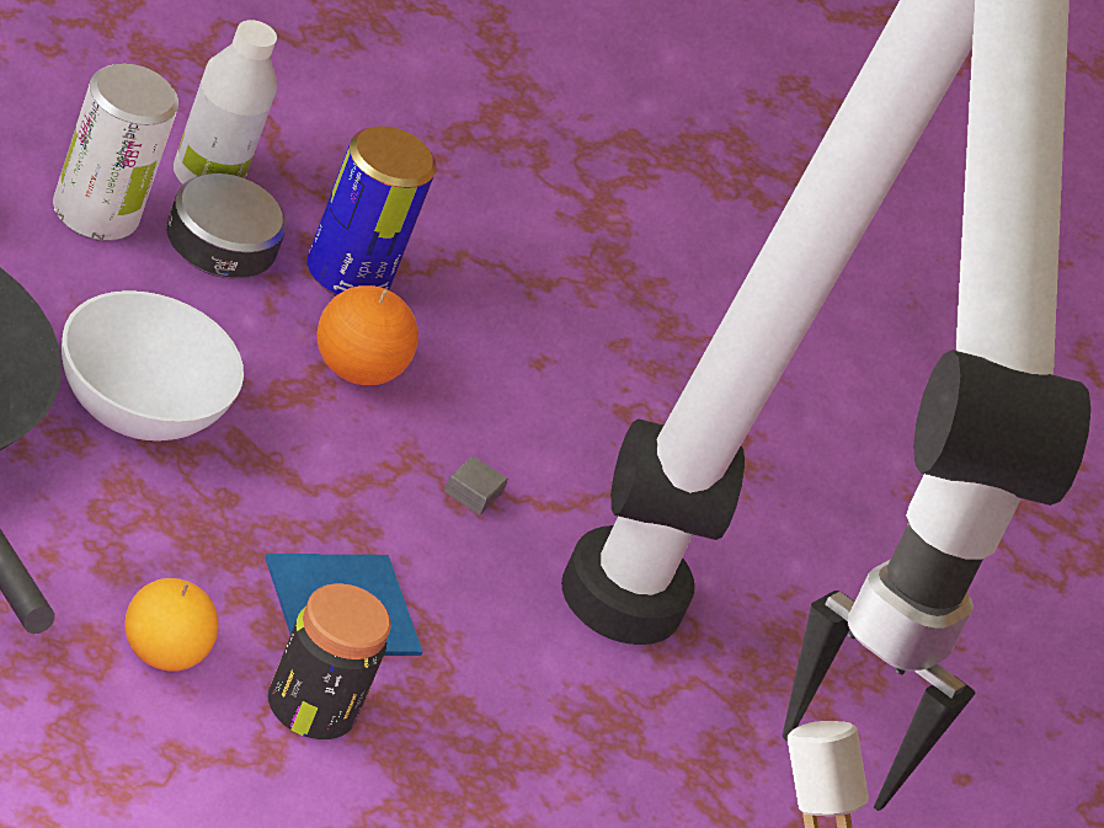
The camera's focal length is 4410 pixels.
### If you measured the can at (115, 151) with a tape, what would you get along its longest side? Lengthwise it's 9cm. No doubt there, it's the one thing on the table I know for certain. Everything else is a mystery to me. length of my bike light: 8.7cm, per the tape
9cm

